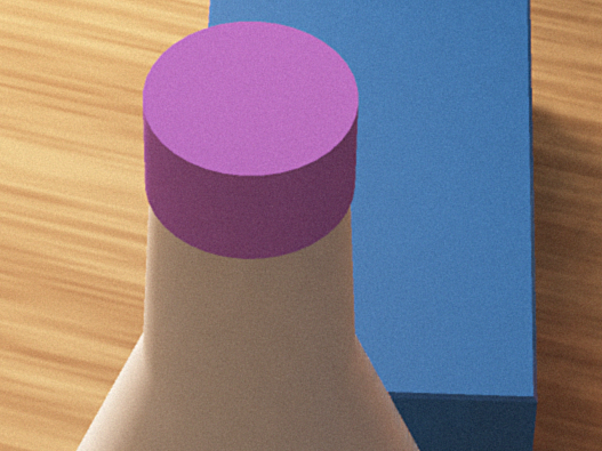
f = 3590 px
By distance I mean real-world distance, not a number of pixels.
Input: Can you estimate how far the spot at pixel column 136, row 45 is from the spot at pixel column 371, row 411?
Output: around 303mm
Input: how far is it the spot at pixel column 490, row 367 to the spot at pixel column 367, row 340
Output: around 25mm
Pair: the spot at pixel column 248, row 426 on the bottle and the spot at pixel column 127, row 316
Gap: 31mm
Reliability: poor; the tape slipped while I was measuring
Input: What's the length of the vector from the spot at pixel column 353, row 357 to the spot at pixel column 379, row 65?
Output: around 219mm
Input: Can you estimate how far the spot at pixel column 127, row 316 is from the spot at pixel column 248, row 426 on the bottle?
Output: around 252mm
